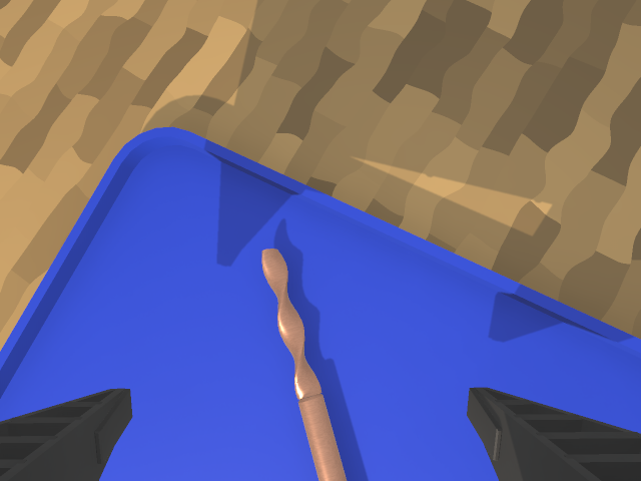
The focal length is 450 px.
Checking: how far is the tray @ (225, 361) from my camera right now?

0.148 m.

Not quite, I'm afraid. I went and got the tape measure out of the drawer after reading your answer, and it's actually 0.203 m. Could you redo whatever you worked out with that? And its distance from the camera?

0.203 m.

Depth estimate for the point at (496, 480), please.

0.18 m.

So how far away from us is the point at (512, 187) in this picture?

0.206 m.

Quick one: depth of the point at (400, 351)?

0.194 m.

